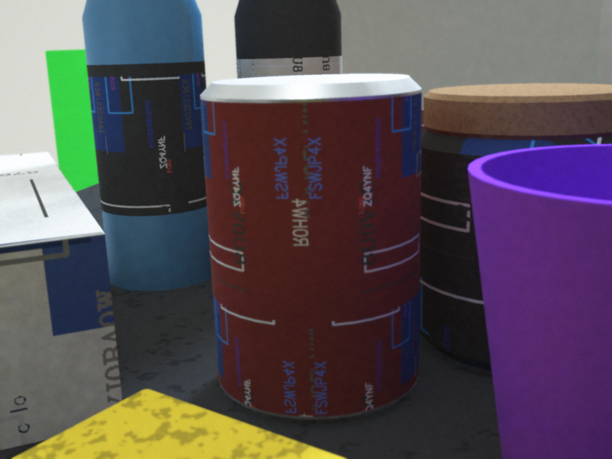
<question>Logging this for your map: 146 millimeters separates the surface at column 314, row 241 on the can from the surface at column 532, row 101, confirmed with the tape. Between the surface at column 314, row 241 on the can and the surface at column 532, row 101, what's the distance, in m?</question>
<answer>0.146 m</answer>
